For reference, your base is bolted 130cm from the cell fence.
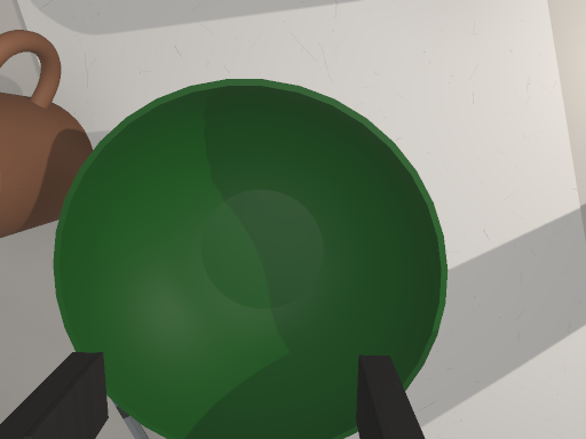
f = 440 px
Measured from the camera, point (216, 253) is 28.2cm away.
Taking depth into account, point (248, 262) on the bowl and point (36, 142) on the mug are 13.4cm apart.
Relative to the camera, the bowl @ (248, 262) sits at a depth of 28.2cm.
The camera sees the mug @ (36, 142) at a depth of 22.2cm.
